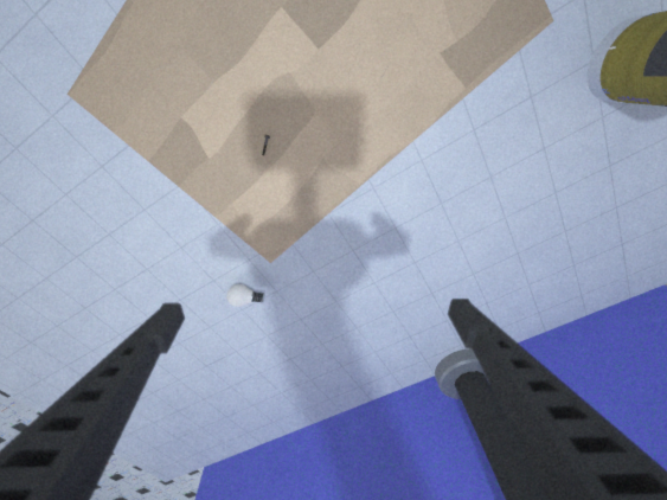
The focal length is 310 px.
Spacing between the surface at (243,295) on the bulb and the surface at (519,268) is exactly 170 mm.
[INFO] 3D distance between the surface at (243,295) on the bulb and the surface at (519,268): 170 mm
